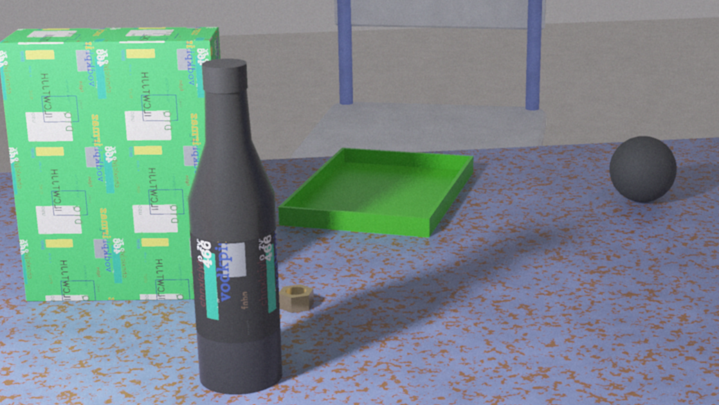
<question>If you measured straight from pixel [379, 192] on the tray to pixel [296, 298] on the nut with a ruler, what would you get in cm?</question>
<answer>About 30.6 centimeters.</answer>
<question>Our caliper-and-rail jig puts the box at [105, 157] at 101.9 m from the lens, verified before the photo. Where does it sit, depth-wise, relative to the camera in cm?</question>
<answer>I think there's been a mix-up: it looks like 101.9 centimeters, not 101.9 m.</answer>
